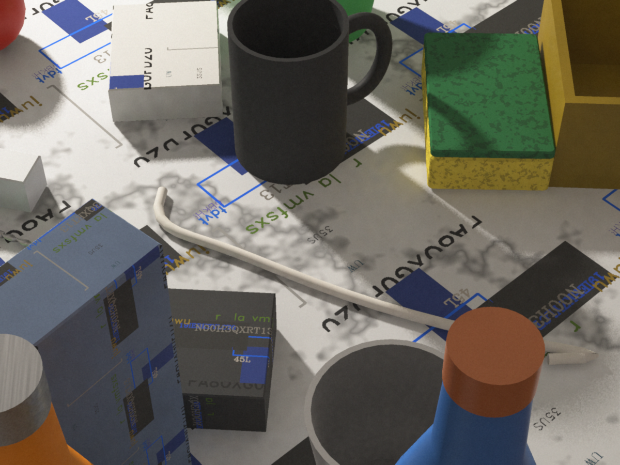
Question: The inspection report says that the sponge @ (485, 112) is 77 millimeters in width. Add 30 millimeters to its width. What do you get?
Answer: 107 millimeters

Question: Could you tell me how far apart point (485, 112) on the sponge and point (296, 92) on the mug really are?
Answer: 125 millimeters

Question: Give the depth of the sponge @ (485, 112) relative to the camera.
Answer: 745 millimeters

